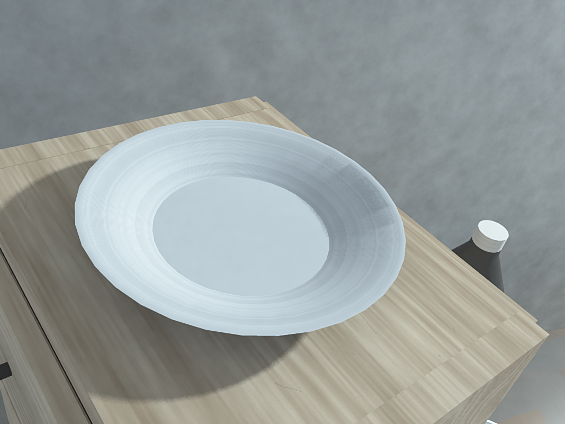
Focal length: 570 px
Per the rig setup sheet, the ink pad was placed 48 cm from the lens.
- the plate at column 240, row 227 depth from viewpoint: 30 cm
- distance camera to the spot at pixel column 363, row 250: 29 cm
